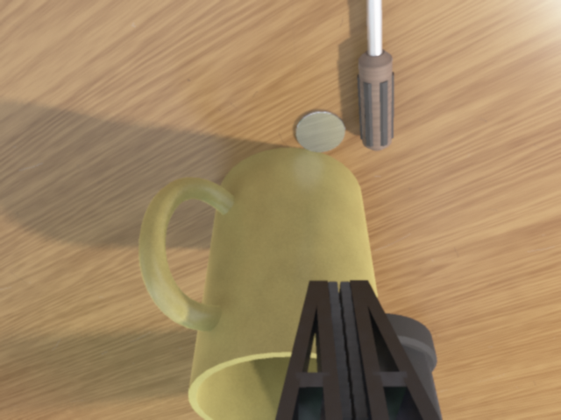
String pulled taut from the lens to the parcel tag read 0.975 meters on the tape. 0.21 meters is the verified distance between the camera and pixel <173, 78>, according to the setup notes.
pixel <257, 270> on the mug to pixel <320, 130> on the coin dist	0.078 meters
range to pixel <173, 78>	0.21 meters
